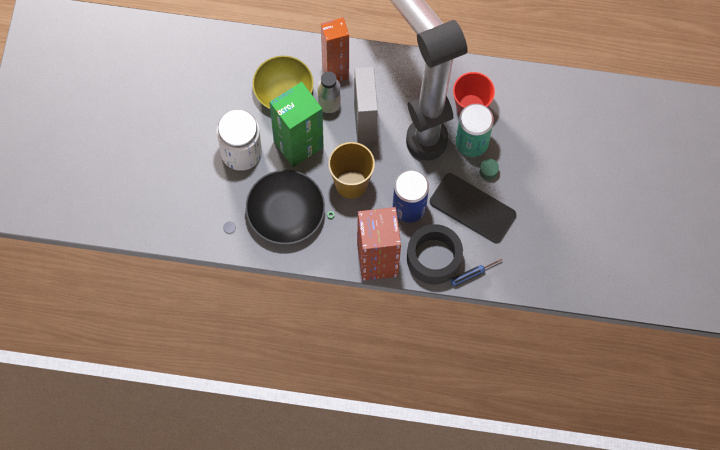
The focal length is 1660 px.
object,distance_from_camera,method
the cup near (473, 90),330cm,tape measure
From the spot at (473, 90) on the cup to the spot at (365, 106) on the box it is 29cm.
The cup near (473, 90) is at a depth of 330cm.
